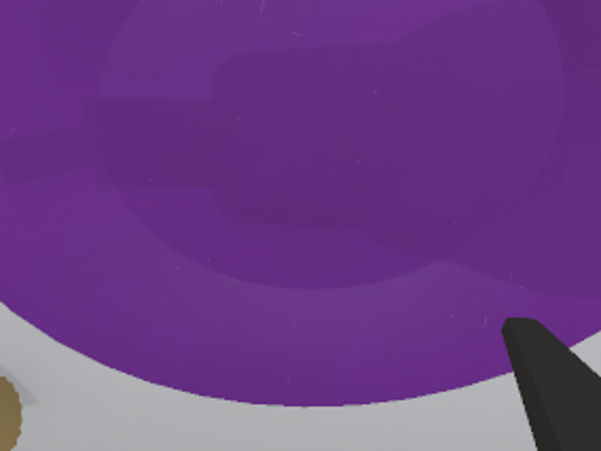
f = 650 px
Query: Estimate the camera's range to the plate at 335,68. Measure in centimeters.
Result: 14.4 cm
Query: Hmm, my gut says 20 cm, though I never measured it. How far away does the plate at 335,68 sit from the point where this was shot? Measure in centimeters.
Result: 14.4 cm
